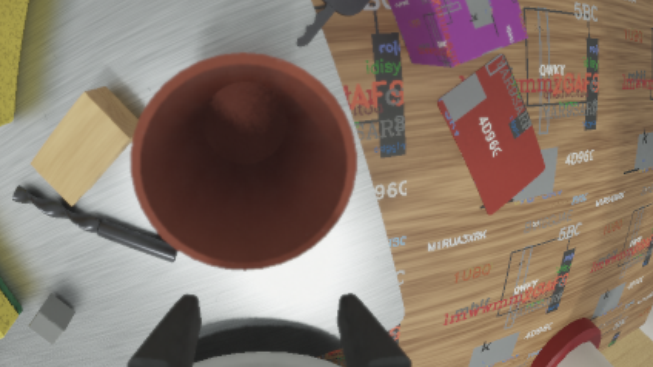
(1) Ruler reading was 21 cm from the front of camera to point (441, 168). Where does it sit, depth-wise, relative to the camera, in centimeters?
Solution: 21 cm
